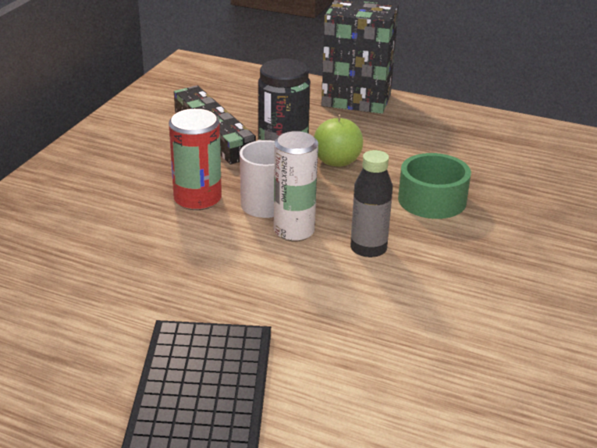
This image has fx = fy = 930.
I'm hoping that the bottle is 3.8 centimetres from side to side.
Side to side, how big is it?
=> 4.4 centimetres.
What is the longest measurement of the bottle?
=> 13.6 centimetres.
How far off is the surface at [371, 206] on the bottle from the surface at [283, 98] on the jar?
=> 22.4 centimetres.
